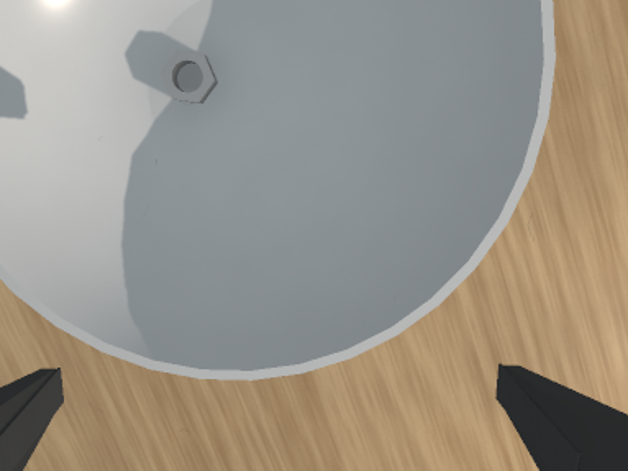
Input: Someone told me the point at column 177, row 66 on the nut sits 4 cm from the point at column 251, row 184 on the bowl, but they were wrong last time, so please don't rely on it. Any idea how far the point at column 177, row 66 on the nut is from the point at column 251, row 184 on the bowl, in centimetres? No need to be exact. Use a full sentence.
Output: The point at column 177, row 66 on the nut and the point at column 251, row 184 on the bowl are 5 cm apart.
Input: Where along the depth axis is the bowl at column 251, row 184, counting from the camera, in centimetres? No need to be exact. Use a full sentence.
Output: The bowl at column 251, row 184 has a depth from the camera of 18 cm.
